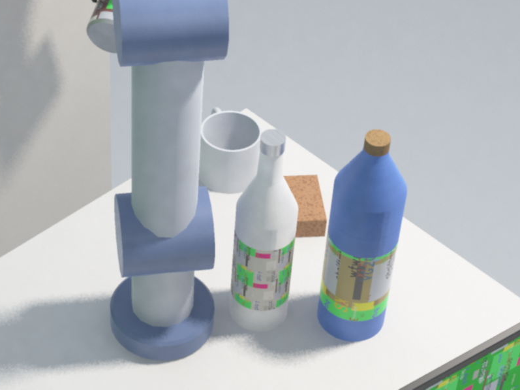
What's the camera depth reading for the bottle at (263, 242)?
1.68 meters

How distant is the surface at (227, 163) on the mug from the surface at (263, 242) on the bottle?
0.28 meters

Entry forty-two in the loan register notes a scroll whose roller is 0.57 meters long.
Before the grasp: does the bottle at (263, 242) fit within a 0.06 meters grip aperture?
No

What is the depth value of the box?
1.92 meters

